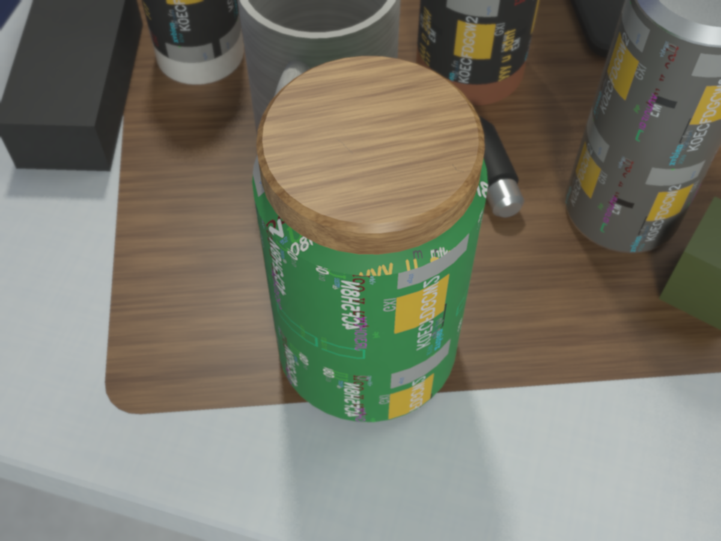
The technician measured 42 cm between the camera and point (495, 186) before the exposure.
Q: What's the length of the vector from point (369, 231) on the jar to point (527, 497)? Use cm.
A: Straight line: 15.1 cm.
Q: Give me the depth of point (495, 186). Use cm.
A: That's 42 cm.
